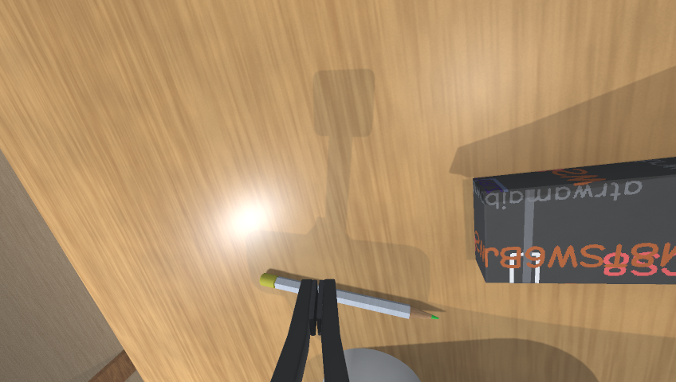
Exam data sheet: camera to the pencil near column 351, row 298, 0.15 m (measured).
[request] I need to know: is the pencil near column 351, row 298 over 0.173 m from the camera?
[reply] nope
